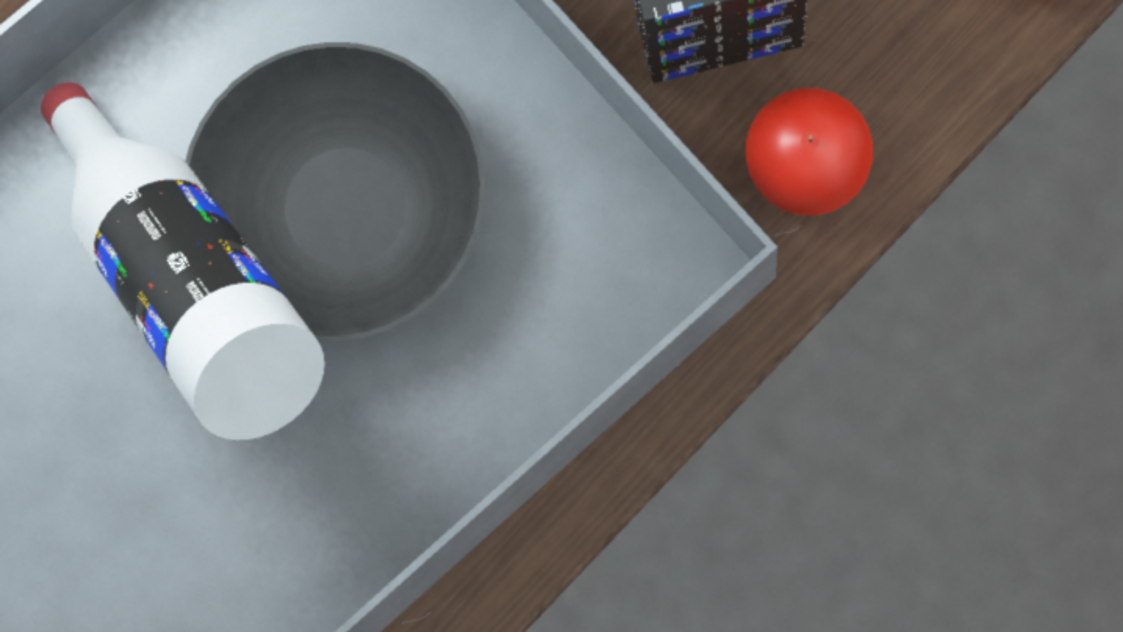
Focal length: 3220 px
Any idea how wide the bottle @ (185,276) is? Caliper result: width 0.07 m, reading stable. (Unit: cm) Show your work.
Real size: about 7.0 cm, as given
No estimate is needed, so the answer is 7.0 cm.
